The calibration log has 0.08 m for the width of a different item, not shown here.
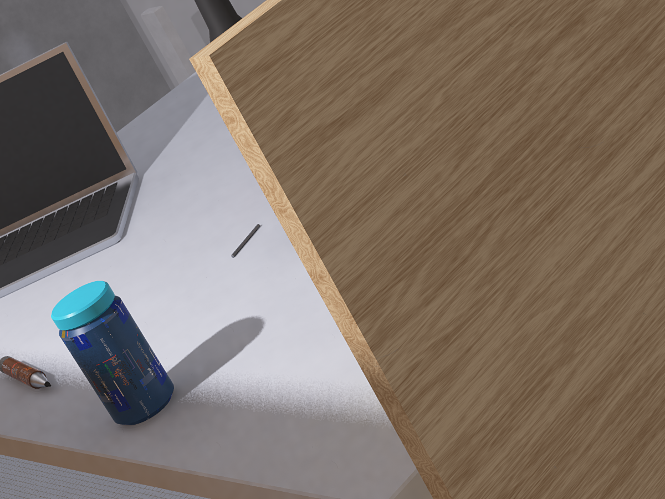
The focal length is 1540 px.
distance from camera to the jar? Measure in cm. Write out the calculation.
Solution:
Actual size ≈ 6.2 cm
Opposite edges: (83, 372), (143, 334)
Size in pixels = √((143 - 83)² + (372 - 334)²) = 71 px
Depth = focal length · actual size / size in pixels = 1540 · 6.2 / 71 = 134.5 cm
